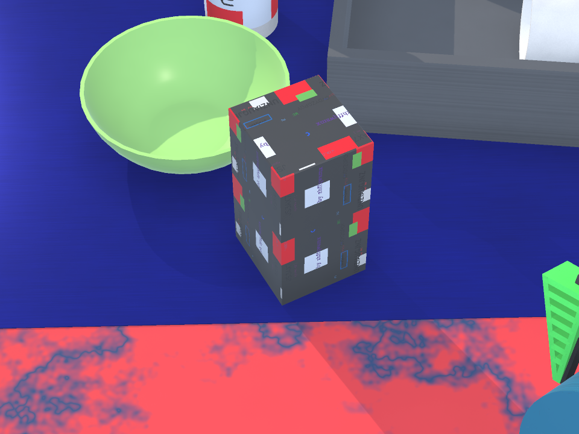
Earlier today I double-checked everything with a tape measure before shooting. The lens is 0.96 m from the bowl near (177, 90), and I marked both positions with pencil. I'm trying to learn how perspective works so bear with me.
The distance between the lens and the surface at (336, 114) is 0.769 m.
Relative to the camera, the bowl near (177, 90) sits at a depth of 0.96 m.
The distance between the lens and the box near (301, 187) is 0.75 m.
